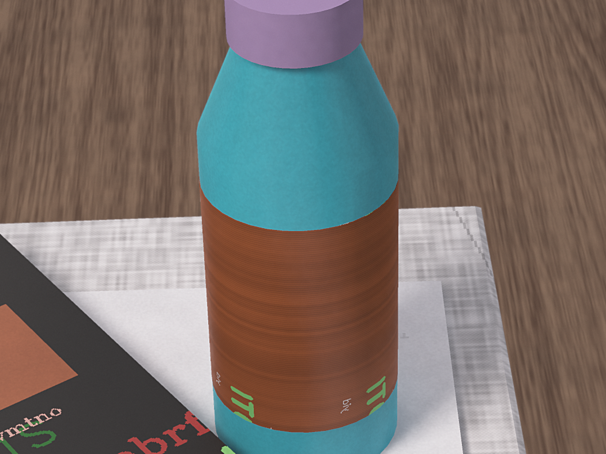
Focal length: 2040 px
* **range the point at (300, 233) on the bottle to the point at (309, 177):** 1.4 centimetres
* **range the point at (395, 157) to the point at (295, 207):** 2.8 centimetres
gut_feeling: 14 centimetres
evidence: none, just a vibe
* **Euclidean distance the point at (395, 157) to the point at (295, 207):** 2.8 centimetres
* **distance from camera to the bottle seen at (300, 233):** 44.8 centimetres
